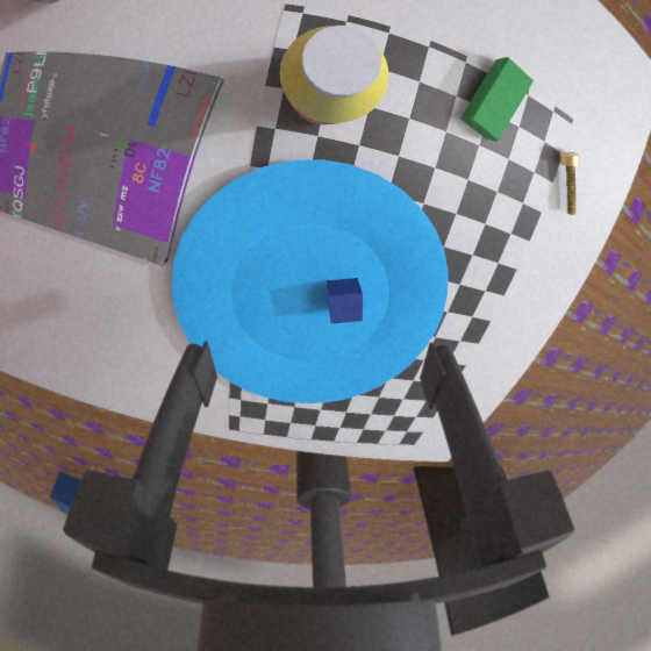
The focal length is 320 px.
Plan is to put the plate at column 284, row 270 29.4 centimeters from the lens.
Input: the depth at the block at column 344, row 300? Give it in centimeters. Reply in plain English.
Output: It's 25 centimeters away.
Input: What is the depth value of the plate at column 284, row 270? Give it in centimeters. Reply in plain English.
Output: It's 26 centimeters away.
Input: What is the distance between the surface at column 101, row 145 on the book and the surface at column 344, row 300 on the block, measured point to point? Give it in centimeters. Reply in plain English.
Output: Somewhere around 23 centimeters.
